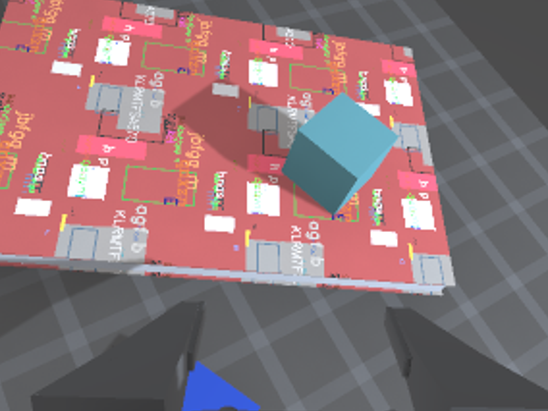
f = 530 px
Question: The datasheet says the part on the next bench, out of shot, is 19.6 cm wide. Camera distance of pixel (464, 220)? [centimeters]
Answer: roughly 27.5 cm

